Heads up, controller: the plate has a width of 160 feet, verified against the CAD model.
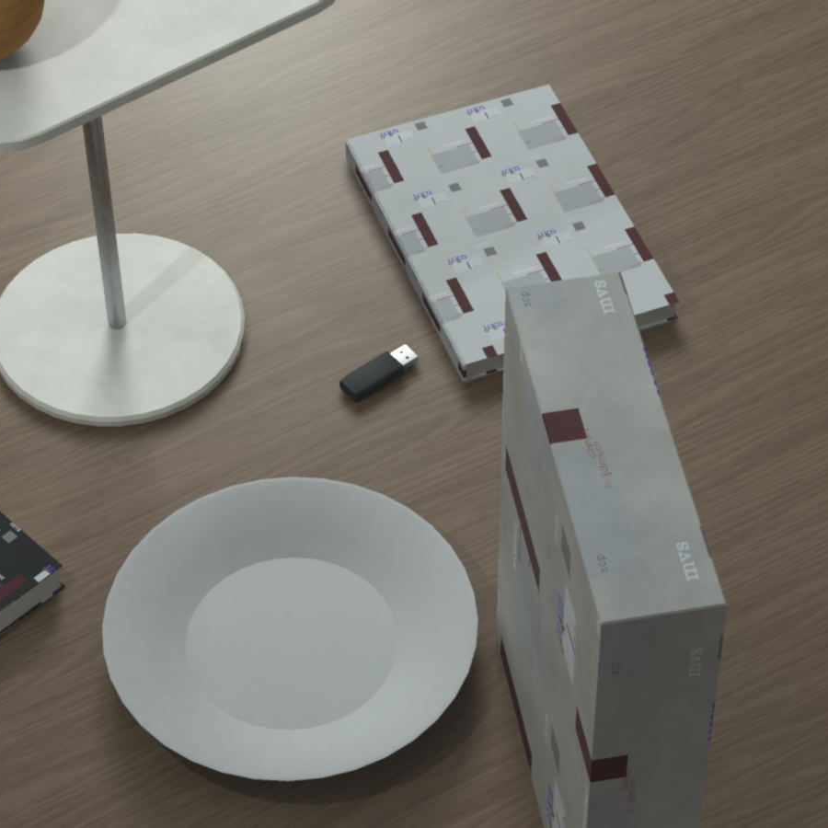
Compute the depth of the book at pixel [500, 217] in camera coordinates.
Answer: 5.7 feet
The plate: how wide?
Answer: 160 feet can't be right. It looks like about 0.6 feet.
